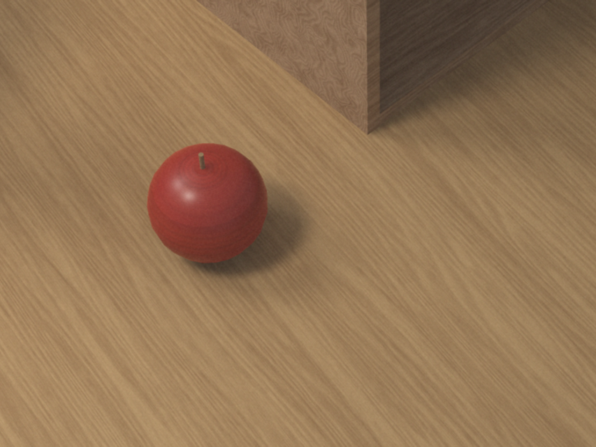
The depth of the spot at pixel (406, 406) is 774 millimeters.
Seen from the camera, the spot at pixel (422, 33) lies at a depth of 911 millimeters.
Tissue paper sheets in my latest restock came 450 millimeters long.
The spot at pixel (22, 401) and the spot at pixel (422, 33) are 309 millimeters apart.
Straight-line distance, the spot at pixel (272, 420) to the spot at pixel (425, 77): 226 millimeters.
